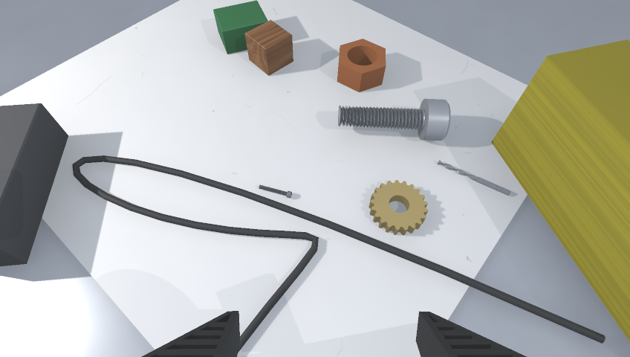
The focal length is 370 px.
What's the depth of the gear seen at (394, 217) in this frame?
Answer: Approx. 24.2 cm.
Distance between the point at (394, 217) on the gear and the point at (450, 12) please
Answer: Approx. 25.8 cm.
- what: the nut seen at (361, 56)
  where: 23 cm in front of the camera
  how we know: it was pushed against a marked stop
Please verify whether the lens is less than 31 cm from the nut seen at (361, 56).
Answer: Yes.
